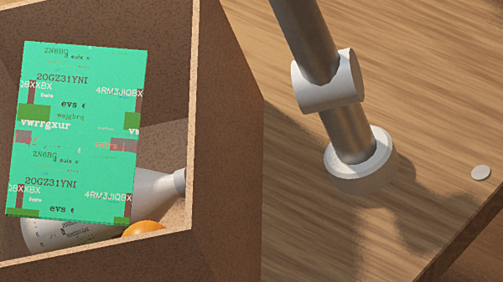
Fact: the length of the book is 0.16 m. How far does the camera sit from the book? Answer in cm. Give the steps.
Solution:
Actual size = 16.0 cm (from the question)
Endpoints: (67, 221), (85, 46)
Size in pixels = sqrt((85 - 67)^2 + (221 - 46)^2) = 176 px
Focal length: about 3190 px
Distance from the camera = focal length * actual size / size in pixels = 3190 * 16.0 / 176 = 290.0 cm
